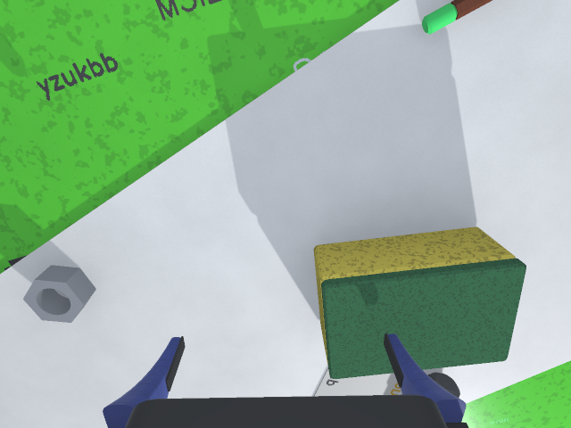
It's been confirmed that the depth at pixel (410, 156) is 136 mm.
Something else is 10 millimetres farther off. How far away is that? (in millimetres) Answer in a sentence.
It works out to 146 millimetres.
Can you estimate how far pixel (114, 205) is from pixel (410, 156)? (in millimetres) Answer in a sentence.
The direct distance between pixel (410, 156) and pixel (114, 205) works out to 125 millimetres.
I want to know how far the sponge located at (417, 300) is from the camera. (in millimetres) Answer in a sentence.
Relative to the camera, the sponge located at (417, 300) sits at a depth of 125 millimetres.
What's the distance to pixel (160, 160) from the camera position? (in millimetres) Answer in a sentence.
The depth at pixel (160, 160) is 135 millimetres.
